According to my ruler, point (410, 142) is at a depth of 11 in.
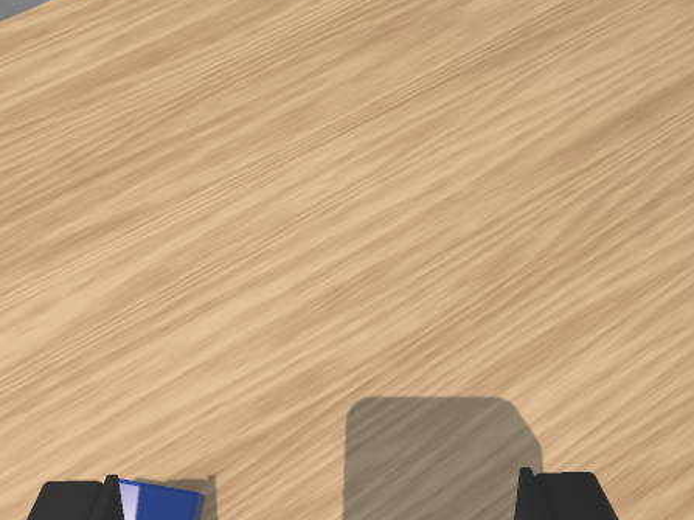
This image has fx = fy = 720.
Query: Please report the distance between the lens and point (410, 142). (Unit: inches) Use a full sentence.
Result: The camera depth at point (410, 142) is 11 in.
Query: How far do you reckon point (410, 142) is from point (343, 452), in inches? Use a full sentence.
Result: A string stretched from point (410, 142) to point (343, 452) would measure 4.7 in.
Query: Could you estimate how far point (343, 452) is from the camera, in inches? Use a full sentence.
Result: The range from the camera to point (343, 452) is 9.3 in.
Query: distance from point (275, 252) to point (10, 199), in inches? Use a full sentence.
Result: Measured in 3D, the distance from point (275, 252) to point (10, 199) is 3.9 in.
